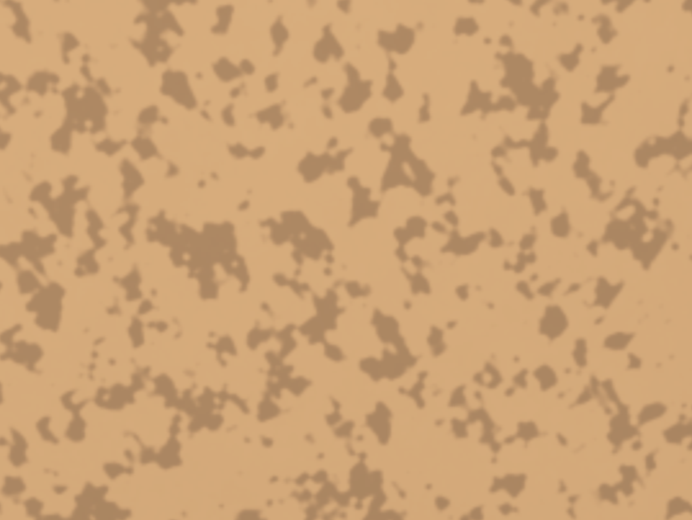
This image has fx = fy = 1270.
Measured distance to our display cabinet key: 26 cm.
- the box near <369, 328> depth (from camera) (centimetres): 12.3
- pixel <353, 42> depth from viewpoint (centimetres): 11.9
